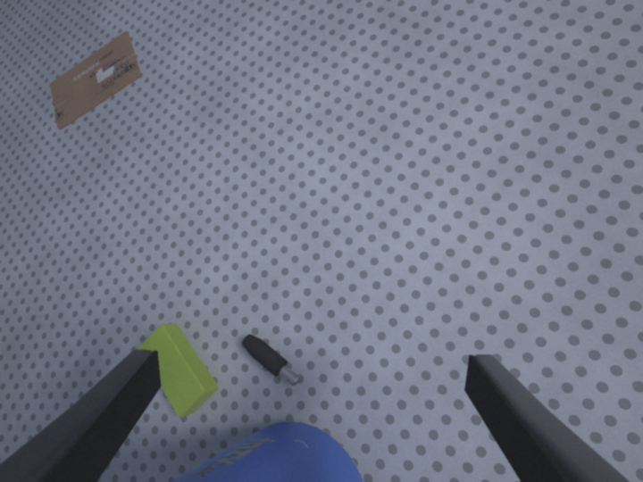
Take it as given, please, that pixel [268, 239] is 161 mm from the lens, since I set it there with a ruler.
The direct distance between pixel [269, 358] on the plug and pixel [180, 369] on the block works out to 38 mm.
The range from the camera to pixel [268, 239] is 161 mm.
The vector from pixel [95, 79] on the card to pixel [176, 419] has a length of 205 mm.
